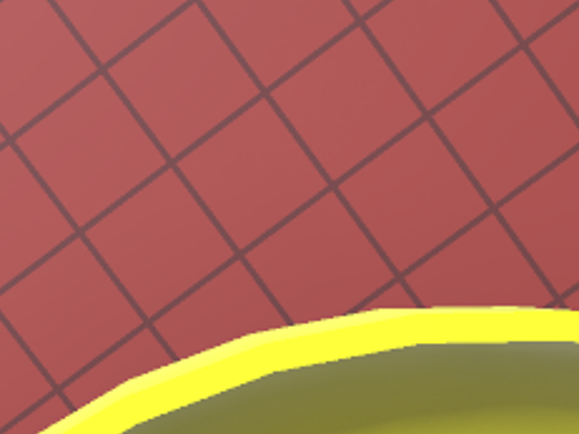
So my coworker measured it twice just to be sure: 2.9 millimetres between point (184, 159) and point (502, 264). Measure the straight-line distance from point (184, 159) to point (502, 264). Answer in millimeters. 2.9 millimetres can't be right. It looks like about 56 millimetres.
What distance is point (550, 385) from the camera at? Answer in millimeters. 155 millimetres
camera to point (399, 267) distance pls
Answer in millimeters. 189 millimetres
